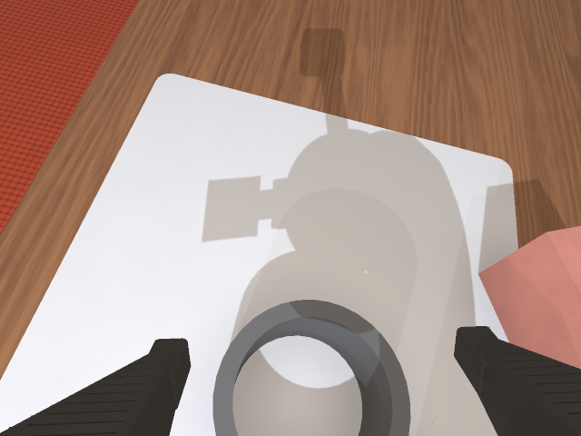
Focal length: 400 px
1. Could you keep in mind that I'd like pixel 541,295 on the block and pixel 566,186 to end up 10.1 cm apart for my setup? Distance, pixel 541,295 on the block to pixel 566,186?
15.1 cm
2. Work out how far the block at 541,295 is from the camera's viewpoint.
23.5 cm
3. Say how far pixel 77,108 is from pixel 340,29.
24.7 cm
